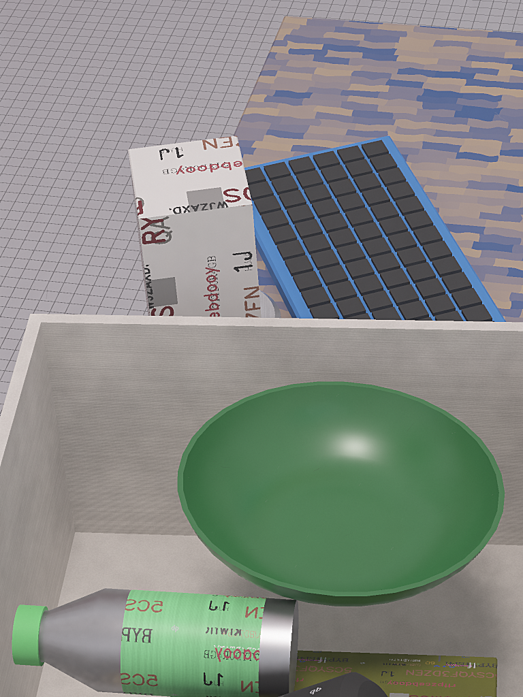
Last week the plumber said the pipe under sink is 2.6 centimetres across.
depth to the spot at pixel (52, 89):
319.2 centimetres
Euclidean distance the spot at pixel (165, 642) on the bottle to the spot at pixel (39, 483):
20.1 centimetres
